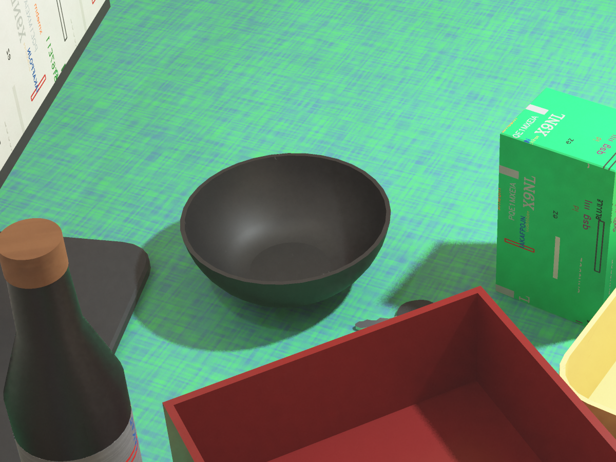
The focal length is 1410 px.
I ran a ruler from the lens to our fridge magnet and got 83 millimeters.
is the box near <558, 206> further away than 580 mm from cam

Yes

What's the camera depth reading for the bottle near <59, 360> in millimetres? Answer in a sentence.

Relative to the camera, the bottle near <59, 360> sits at a depth of 662 mm.

